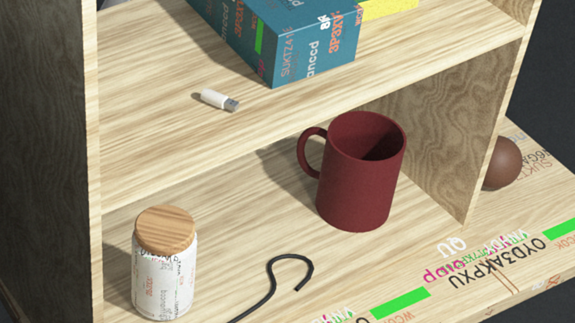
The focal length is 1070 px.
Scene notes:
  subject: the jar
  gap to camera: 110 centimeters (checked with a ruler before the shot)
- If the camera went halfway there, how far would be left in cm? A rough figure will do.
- That comes to 55 centimeters.
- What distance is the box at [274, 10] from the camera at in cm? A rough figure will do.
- 99 centimeters.
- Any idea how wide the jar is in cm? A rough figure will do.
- 7 centimeters
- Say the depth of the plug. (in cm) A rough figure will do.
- 97 centimeters.
